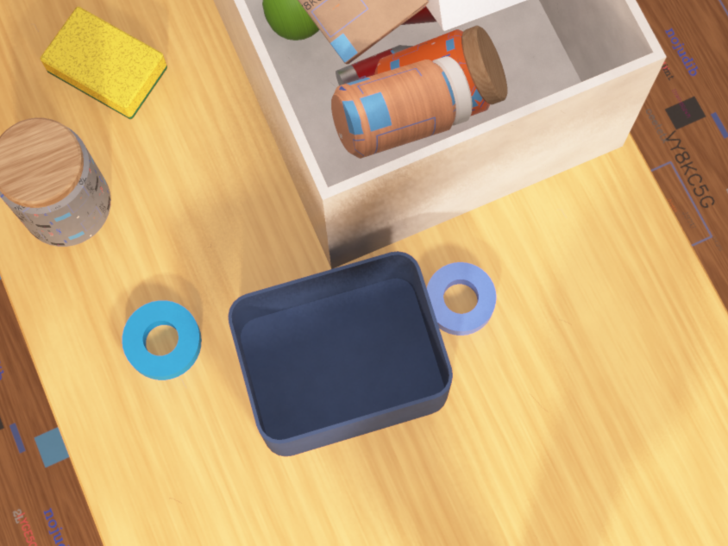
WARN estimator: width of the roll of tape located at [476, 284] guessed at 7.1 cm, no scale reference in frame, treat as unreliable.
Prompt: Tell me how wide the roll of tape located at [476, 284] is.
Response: 5.8 cm.

